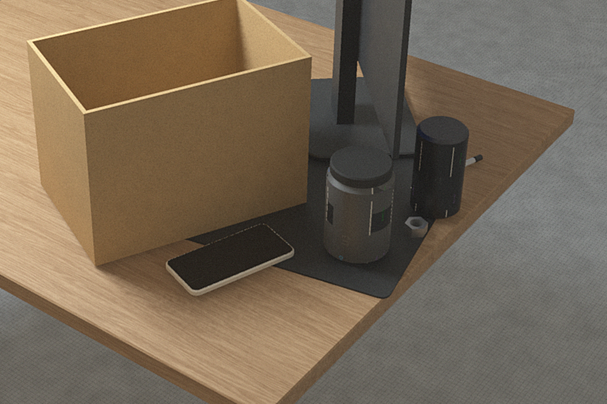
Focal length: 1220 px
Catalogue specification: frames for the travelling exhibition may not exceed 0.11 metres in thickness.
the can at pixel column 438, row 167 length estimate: 0.13 metres
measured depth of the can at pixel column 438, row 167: 1.54 metres
